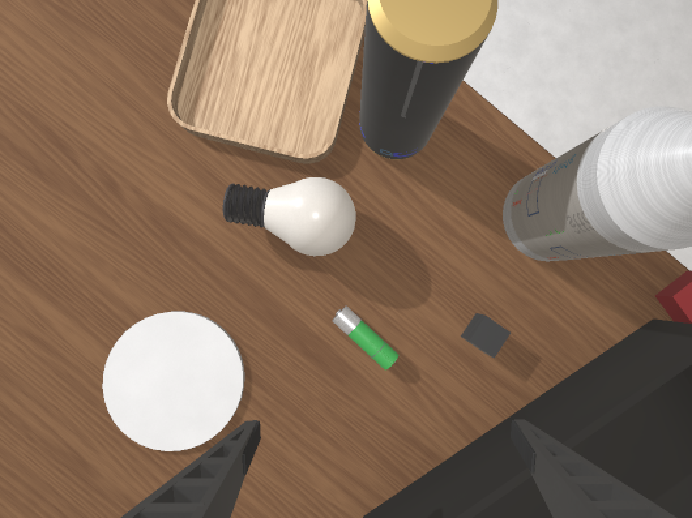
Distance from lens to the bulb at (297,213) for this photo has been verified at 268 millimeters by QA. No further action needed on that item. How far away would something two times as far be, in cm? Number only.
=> 53.6
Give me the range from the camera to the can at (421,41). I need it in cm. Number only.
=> 17.2
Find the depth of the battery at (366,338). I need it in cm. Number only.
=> 30.3
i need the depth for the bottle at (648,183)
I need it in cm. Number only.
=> 17.9
